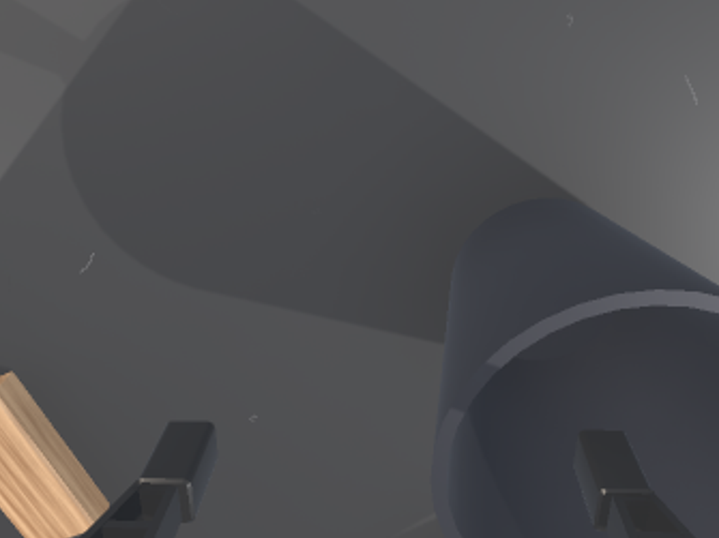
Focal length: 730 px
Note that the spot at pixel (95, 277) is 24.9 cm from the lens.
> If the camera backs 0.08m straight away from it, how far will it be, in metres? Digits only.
0.329
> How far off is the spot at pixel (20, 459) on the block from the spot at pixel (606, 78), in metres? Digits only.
0.232
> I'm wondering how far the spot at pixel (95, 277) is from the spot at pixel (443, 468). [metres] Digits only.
0.147
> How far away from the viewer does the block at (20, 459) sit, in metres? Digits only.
0.261
